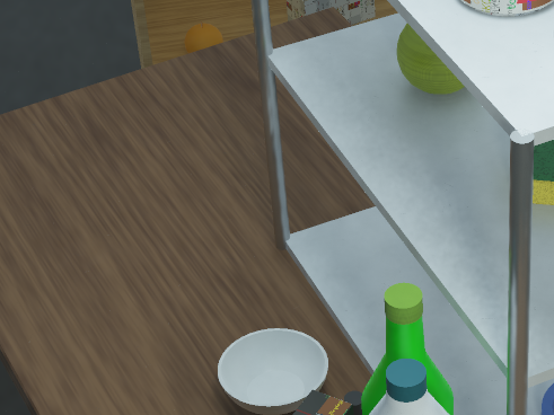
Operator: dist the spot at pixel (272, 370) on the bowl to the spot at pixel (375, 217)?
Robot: ~0.25 meters.
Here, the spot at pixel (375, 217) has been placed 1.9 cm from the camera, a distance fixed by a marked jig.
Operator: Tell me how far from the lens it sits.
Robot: That 1.9 cm doesn't fit this picture. I'd estimate 1.88 meters.
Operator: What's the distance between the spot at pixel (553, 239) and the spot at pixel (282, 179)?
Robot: ~0.42 meters.
